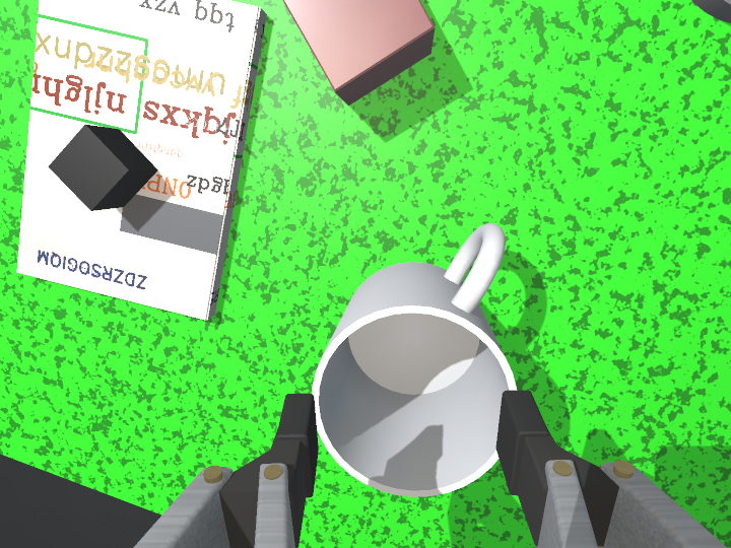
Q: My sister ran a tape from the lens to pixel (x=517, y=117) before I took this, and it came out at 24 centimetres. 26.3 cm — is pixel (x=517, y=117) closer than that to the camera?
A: Yep
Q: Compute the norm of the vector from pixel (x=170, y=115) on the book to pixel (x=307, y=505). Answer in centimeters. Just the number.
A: 22.2
